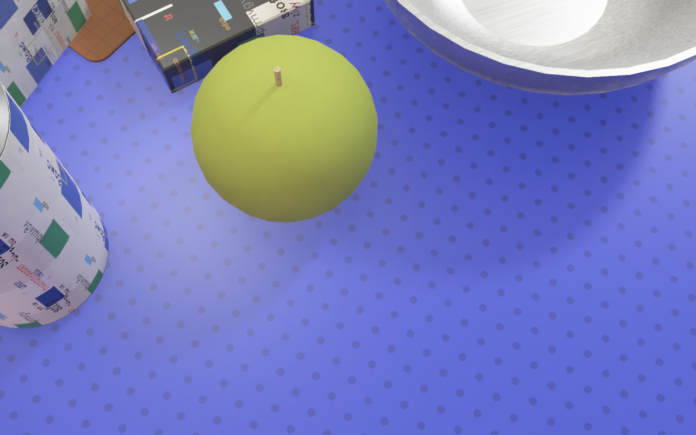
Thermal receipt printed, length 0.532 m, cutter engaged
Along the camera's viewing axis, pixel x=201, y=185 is 0.365 m out.
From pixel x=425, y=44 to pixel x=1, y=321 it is 0.215 m.
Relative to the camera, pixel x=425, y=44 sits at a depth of 0.345 m.
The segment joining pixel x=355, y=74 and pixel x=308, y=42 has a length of 0.023 m.
